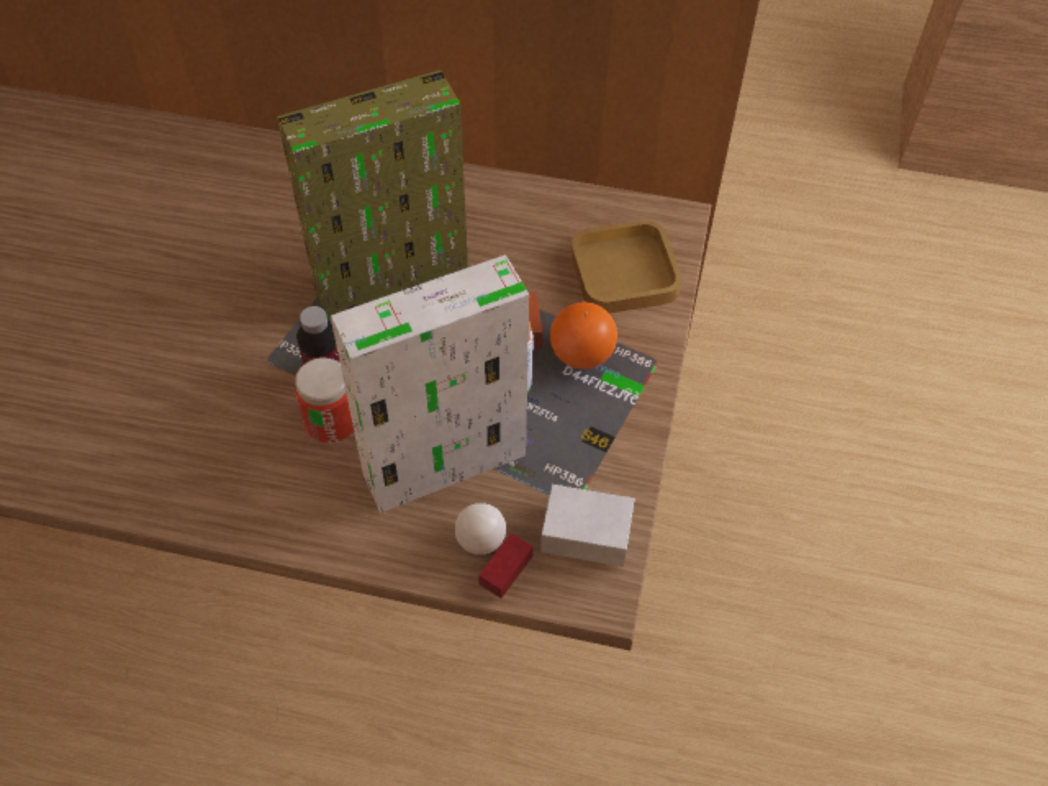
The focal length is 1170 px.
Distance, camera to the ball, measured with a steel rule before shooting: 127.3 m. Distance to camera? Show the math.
127.3 m can't be right, so I'll go by the picture.
Physical size ≈ 5.3 cm
Opposite edges: (463, 546), (497, 511)
Apparent size = √((497 - 463)² + (546 - 511)²) = 49 px
Depth = focal length × physical size / apparent size = 1170 × 5.3 / 49 = 126.6 cm
